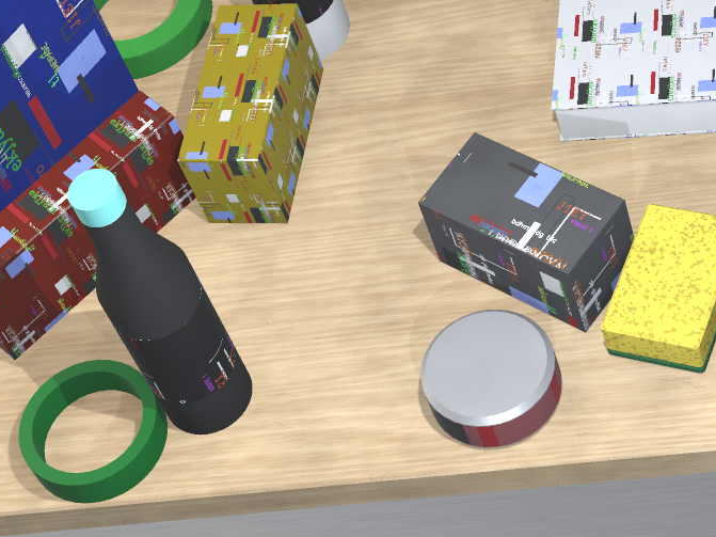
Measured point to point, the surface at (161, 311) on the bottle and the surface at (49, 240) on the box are 0.17m apart.
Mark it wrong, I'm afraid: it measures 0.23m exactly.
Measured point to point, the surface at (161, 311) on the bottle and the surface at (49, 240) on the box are 0.23m apart.
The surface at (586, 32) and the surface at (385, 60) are 0.21m apart.
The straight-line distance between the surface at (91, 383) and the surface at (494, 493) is 1.14m.
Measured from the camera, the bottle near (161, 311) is 1.84m away.
